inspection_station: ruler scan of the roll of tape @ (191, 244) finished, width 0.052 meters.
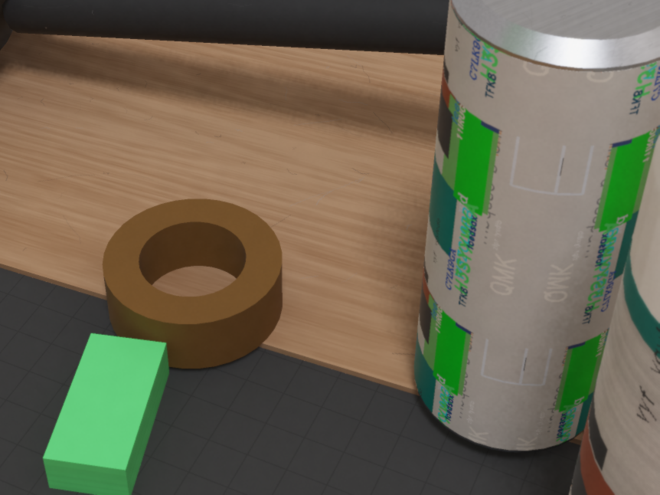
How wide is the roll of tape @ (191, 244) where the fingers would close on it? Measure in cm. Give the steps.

True size = 5.2 cm (your figure)
So the width is 5.2 cm.
